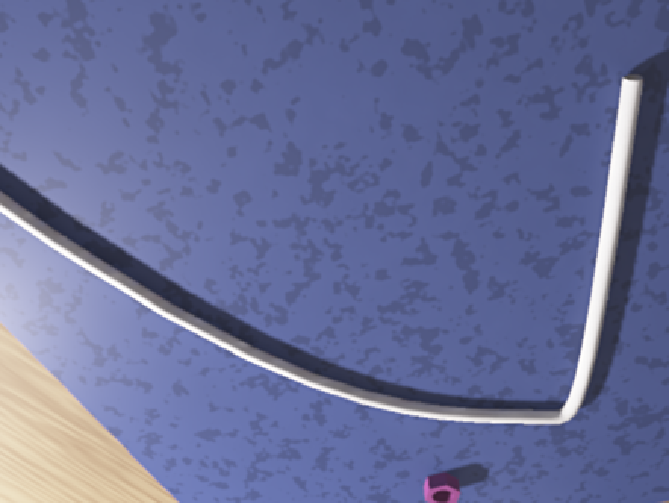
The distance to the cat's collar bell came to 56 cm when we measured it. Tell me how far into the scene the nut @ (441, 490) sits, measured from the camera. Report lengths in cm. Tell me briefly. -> It's 32 cm away.
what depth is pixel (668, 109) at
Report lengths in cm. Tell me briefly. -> Pixel (668, 109) sits about 22 cm away.
